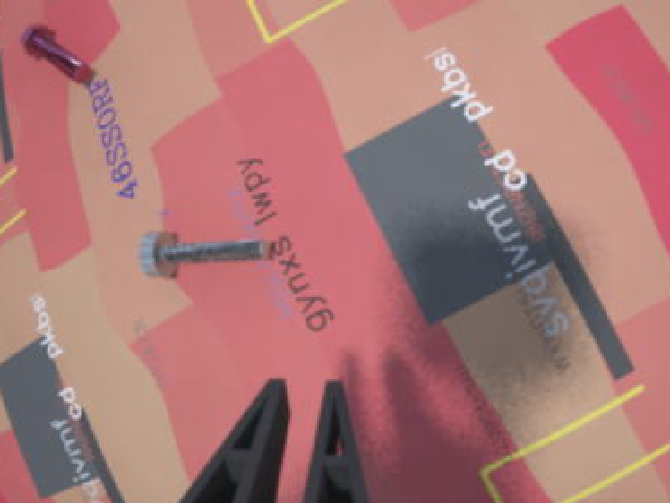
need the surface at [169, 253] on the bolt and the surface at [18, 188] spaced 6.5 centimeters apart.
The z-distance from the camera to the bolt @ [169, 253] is 15.6 centimeters.
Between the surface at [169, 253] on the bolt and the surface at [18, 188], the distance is 9 centimeters.
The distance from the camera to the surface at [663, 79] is 13.1 centimeters.
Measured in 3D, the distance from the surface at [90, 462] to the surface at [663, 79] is 22.7 centimeters.
